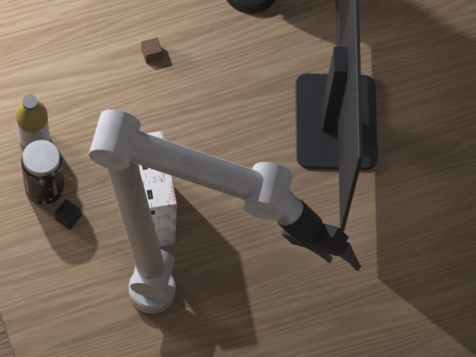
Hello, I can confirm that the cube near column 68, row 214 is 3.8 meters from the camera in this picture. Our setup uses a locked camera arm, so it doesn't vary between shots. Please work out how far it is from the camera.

3.8 meters

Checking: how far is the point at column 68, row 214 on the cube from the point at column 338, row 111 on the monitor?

0.59 meters

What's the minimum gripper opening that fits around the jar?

0.08 meters

